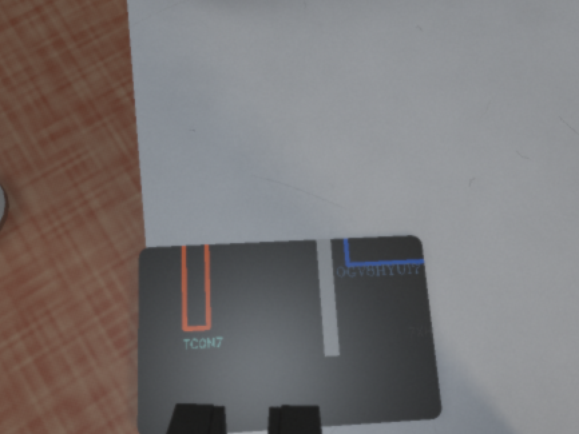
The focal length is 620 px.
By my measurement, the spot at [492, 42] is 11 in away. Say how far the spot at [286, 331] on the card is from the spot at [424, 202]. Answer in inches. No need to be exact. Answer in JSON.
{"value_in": 3}
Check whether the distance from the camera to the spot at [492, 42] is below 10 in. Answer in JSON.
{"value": false}
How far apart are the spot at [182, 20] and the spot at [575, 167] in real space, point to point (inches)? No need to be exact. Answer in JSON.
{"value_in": 7}
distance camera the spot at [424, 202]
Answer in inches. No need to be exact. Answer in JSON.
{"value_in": 10}
